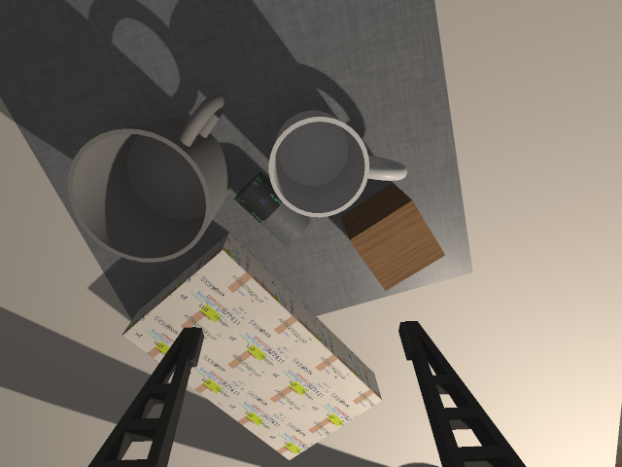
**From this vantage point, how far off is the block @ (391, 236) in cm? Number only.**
28.6

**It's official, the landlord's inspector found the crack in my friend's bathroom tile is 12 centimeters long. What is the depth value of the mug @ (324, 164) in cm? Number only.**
31.6

